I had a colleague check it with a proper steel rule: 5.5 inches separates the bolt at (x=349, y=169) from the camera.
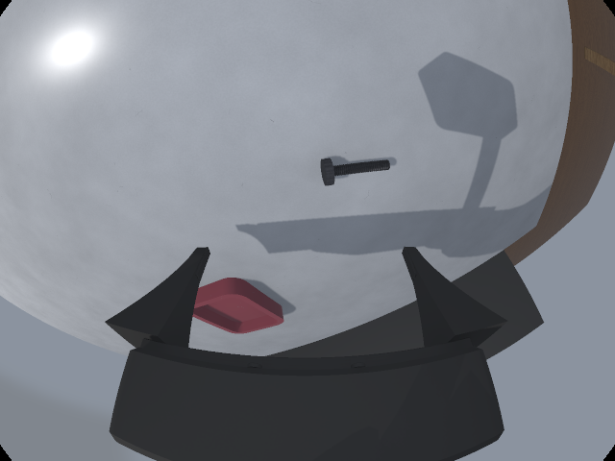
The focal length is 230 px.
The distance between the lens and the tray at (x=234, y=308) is 10.7 inches.
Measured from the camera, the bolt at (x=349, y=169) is 5.5 inches away.
